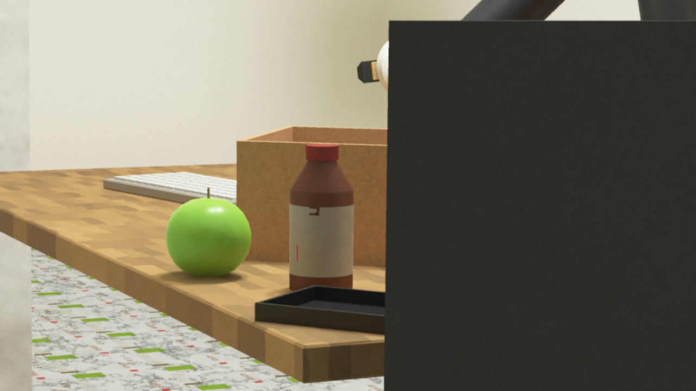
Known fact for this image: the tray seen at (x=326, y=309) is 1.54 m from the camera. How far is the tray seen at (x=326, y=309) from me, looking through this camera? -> 1.54 m
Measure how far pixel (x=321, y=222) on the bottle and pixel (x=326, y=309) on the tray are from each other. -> 0.11 m
